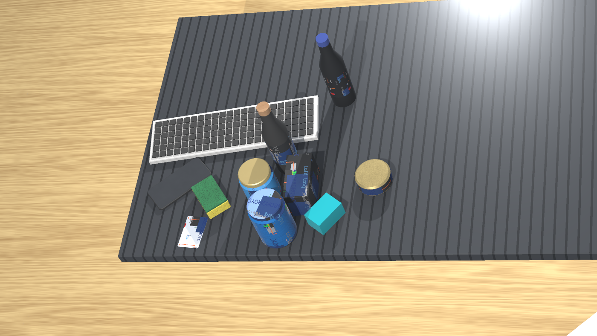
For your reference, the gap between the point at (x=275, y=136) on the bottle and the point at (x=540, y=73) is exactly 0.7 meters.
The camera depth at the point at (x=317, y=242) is 3.1 meters.
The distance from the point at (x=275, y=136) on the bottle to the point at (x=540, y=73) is 0.7 meters.
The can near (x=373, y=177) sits 3.2 meters from the camera.
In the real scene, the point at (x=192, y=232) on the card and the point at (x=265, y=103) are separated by 0.4 meters, point to point.
